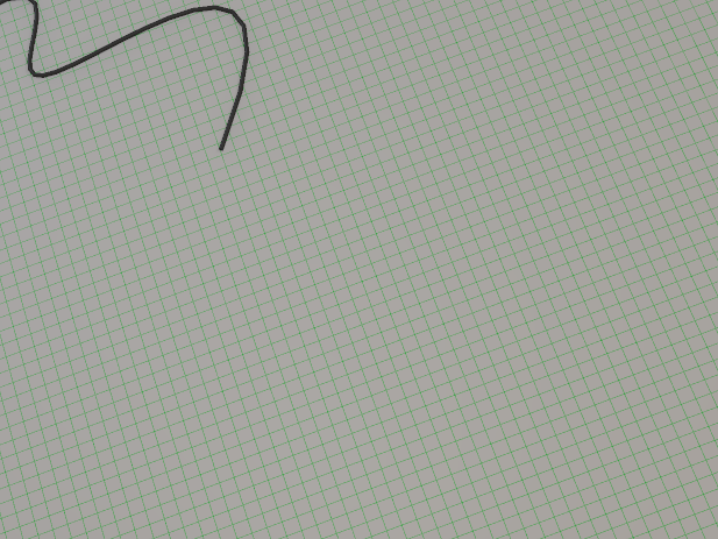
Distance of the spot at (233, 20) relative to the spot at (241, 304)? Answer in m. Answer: 0.27 m.
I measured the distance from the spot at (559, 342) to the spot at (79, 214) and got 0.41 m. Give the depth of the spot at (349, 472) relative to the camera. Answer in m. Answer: 1.48 m.
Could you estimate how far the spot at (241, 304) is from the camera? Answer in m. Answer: 1.56 m.
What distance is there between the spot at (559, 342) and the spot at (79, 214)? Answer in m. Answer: 0.41 m.
